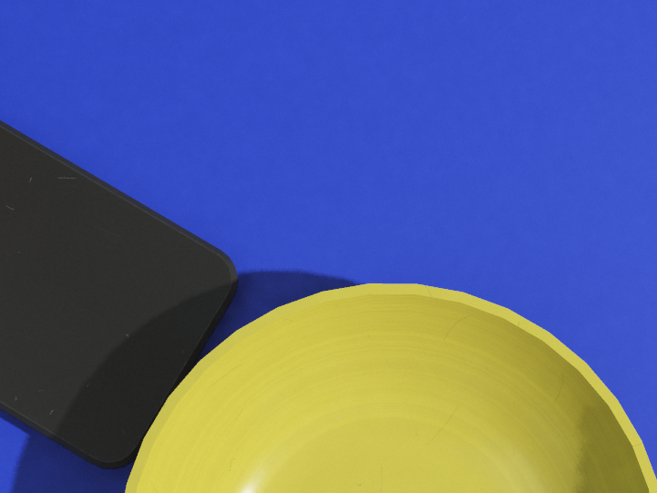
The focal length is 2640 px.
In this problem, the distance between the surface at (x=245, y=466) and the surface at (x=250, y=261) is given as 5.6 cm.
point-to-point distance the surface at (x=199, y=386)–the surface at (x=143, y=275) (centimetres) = 4.2
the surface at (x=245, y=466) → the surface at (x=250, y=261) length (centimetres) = 5.6
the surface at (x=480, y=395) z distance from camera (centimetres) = 69.2
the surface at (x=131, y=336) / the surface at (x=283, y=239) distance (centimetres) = 4.9
